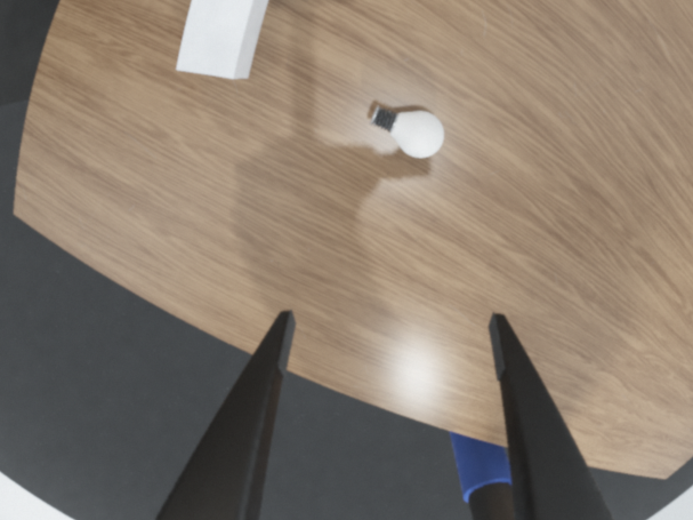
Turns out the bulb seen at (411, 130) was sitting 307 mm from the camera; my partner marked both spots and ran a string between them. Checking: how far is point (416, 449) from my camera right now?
The z-distance from the camera to point (416, 449) is 1741 mm.
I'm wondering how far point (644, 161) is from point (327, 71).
The segment joining point (327, 71) and point (644, 161) has a length of 378 mm.
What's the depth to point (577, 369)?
The scene depth at point (577, 369) is 485 mm.
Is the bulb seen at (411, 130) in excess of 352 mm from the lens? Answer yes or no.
No.
